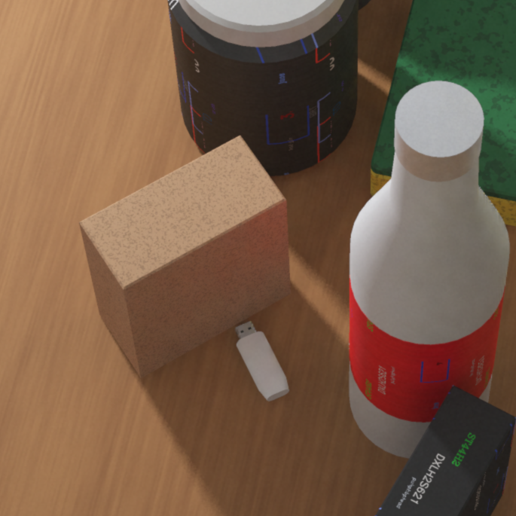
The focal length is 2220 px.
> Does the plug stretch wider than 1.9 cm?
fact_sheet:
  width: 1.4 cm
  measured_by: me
no
